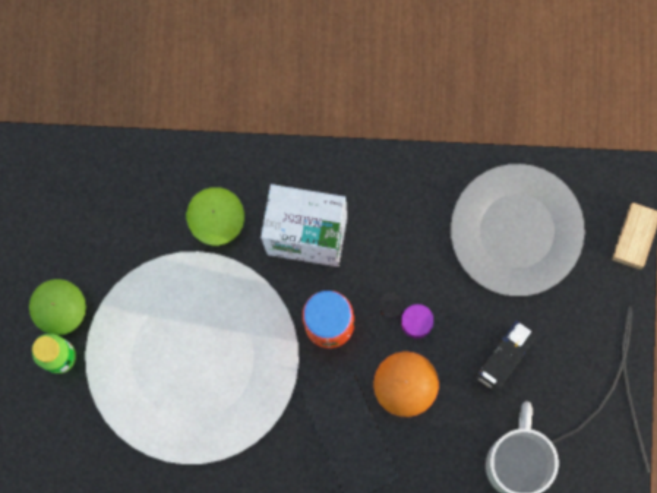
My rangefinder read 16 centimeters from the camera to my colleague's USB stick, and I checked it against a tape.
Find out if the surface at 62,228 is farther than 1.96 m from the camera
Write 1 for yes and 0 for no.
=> 1
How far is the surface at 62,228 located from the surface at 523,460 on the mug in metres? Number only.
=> 0.65
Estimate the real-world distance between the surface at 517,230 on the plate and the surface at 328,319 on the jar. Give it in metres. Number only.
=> 0.3
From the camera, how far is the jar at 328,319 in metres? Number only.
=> 2.57
